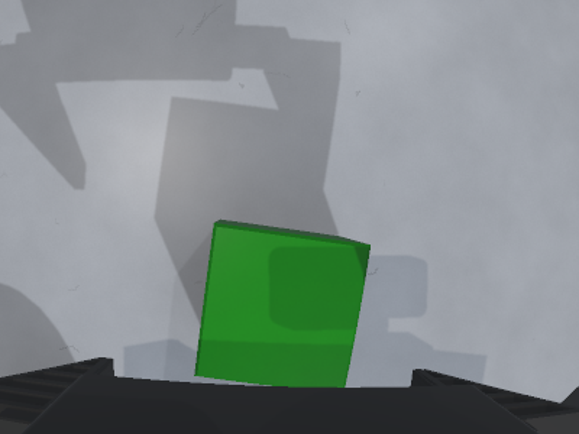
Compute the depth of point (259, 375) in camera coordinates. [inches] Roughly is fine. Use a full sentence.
The depth of point (259, 375) is 6 inches.
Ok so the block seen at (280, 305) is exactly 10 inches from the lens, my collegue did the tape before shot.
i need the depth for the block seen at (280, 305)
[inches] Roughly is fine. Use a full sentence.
Measured from the camera, the block seen at (280, 305) is 10 inches away.
